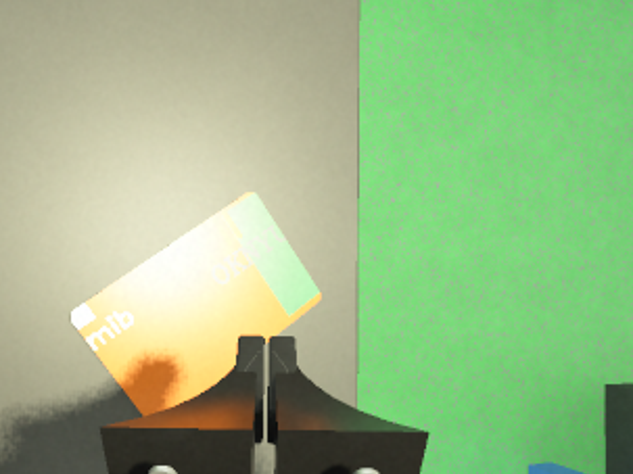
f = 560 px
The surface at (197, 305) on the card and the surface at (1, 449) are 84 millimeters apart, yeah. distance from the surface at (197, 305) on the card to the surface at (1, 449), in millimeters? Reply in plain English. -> Based on your figure, 84 millimeters.
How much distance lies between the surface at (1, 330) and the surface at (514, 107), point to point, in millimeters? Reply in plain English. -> It comes to 1463 millimeters.
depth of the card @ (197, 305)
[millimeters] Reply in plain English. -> The depth is 214 millimeters.
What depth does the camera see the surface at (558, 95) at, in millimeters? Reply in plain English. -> 1540 millimeters from the camera.
